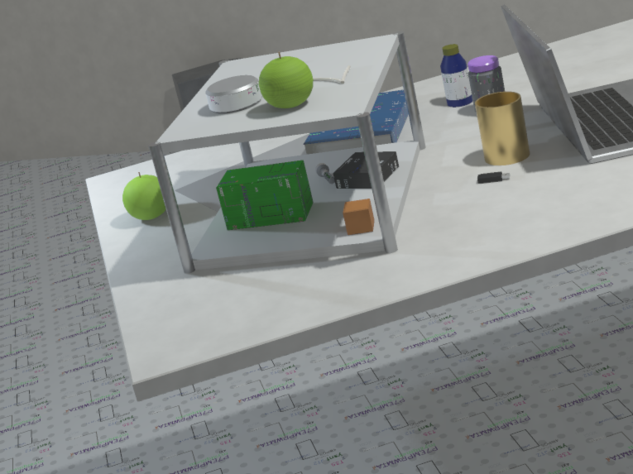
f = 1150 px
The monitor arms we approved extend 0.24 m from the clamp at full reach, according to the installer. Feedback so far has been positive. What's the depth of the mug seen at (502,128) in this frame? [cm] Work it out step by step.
True span ≈ 7.1 cm
Opposite edges: (480, 132), (524, 125)
Span in pixels = sqrt((524 - 480)^2 + (132 - 125)^2) = 45 px
Depth = focal length * true span / span in pixels = 1150 * 7.1 / 45 = 181.4 cm
